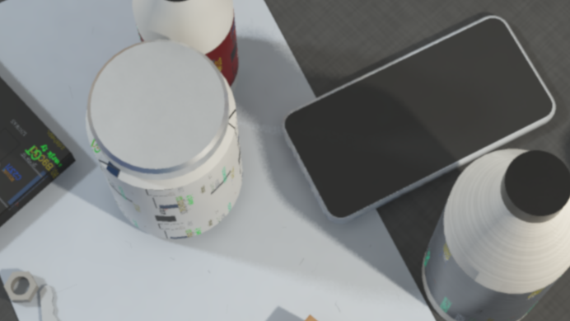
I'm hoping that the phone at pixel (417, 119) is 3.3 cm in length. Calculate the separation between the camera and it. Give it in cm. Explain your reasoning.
Real span ~ 15.3 cm
Edge pixels: (303, 174), (529, 61)
Span in the image = sqrt((529 - 303)**2 + (174 - 61)**2) = 253 px
Focal length ~ 1360 px
Distance from the camera = focal length * real span / span in the image = 1360 * 15.3 / 253 = 82.2 cm
